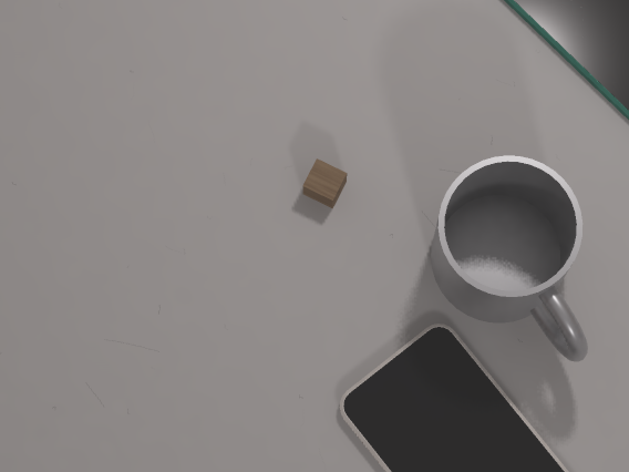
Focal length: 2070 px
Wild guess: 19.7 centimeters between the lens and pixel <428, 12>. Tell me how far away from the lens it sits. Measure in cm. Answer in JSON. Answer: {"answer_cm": 112.5}
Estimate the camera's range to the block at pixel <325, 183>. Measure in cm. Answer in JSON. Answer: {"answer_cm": 108.5}
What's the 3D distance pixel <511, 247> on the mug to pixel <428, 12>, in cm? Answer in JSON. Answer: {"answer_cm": 13.8}
